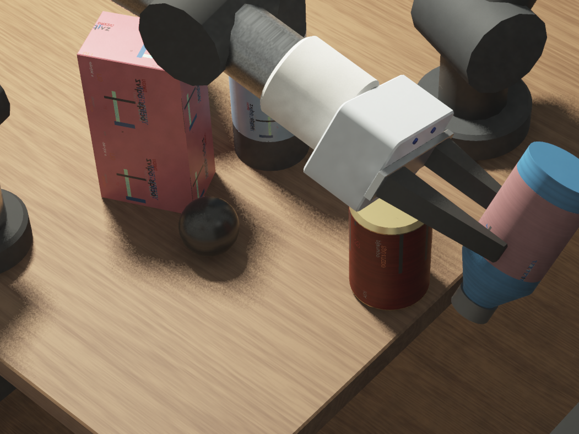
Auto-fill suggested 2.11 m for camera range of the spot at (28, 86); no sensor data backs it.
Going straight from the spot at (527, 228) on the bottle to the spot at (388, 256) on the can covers 0.347 m.
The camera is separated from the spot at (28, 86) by 1.618 m.
